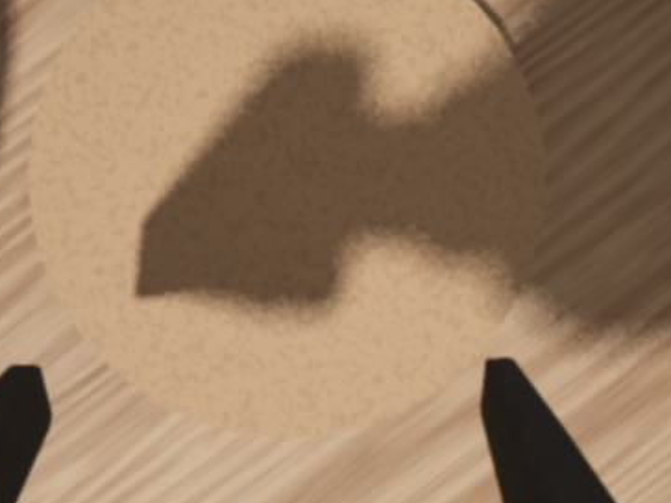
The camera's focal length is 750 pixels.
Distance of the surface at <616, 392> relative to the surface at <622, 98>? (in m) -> 0.056 m
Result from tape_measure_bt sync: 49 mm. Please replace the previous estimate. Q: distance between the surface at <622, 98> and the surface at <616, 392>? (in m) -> 0.049 m
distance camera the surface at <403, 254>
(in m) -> 0.121 m
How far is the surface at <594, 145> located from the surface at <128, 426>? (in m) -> 0.09 m
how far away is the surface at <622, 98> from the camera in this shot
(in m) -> 0.122 m
